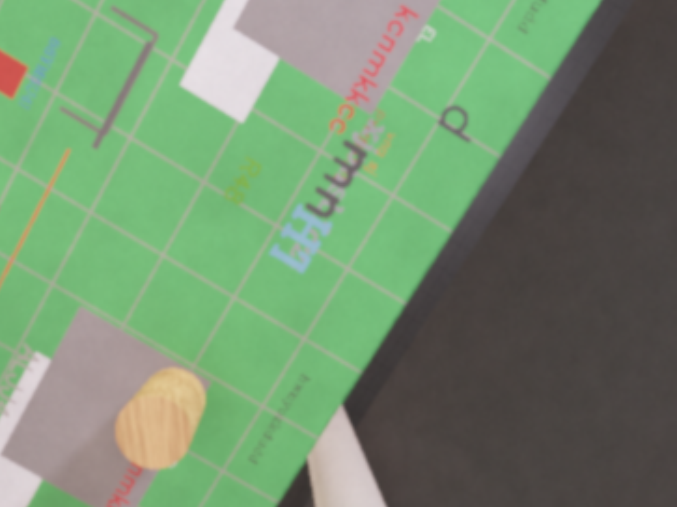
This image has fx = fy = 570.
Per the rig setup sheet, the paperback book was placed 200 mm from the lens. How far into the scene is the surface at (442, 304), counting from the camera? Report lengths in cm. ~115.6 cm
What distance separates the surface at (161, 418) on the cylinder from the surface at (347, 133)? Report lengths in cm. ~17 cm
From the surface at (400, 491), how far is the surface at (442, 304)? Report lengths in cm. ~42.4 cm
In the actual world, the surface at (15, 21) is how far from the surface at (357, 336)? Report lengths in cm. ~23.8 cm
